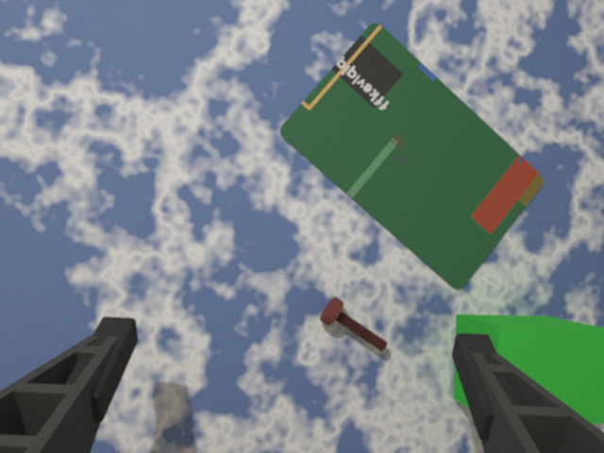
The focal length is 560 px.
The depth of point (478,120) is 204mm.
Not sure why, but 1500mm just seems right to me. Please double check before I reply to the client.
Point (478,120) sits 204mm from the camera.
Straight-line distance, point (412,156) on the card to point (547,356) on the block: 79mm.
